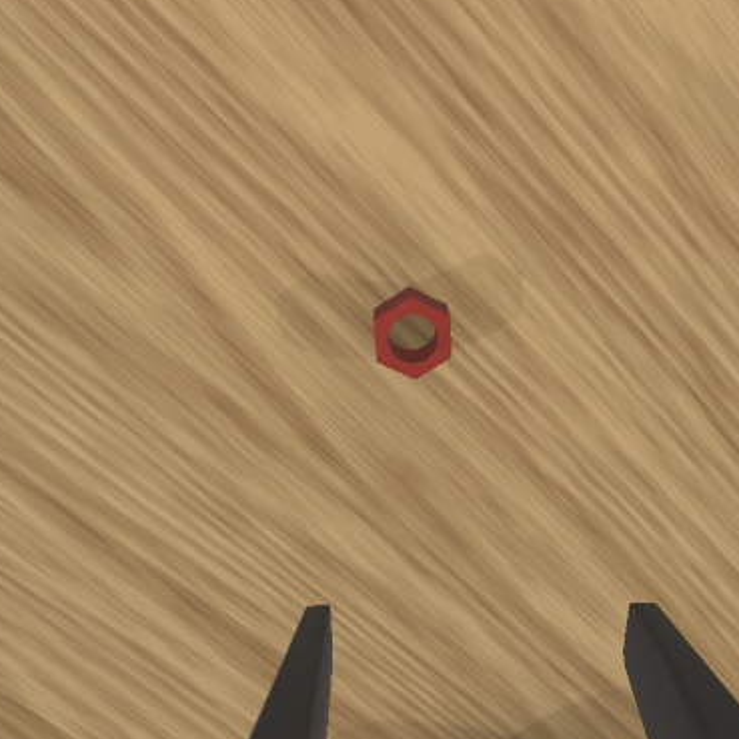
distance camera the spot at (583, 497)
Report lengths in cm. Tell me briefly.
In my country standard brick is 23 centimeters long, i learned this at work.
Somewhere near 23 centimeters.
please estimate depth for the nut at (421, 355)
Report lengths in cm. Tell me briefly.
Roughly 21 centimeters from the viewpoint.
